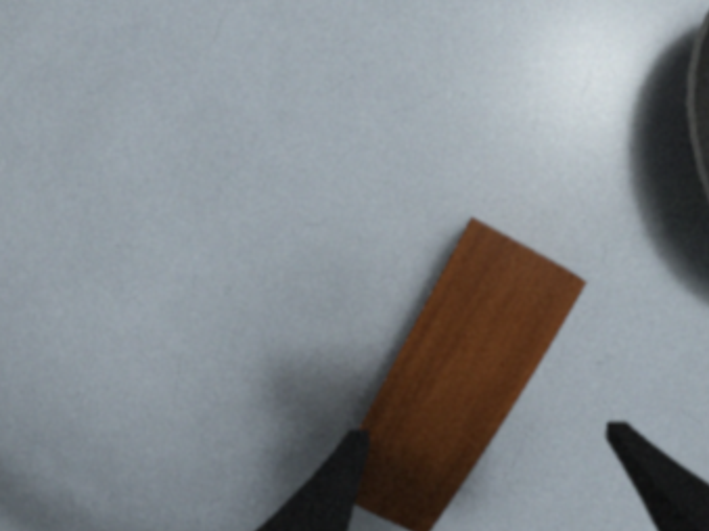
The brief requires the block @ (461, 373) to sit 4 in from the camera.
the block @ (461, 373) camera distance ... 7 in
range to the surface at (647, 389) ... 8 in
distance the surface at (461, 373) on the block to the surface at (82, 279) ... 9 in
